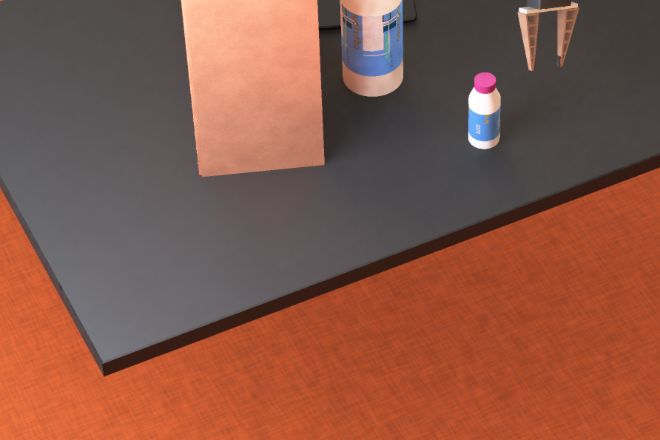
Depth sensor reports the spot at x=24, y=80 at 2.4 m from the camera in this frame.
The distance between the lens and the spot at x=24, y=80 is 2.4 m.
